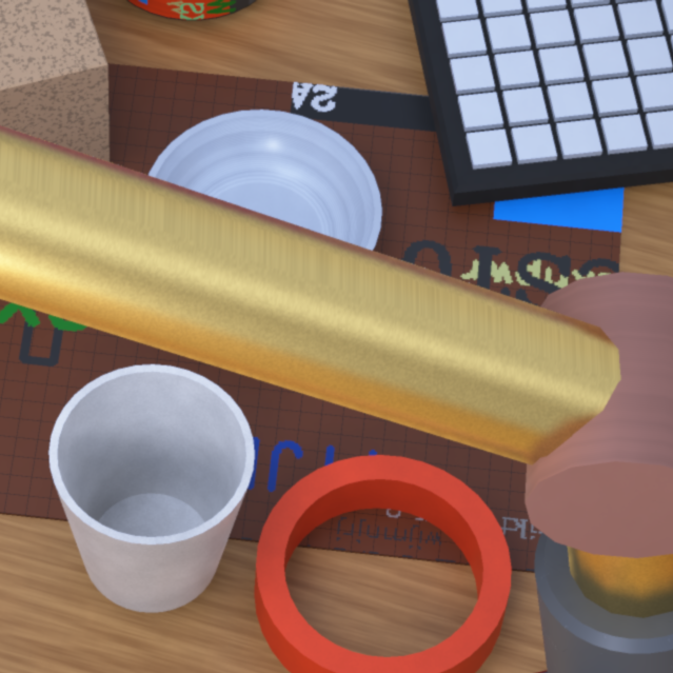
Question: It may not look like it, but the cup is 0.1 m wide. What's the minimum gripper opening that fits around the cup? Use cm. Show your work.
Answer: Real size = 10.0 cm (given)
No estimate is needed, so the answer is 10.0 cm.
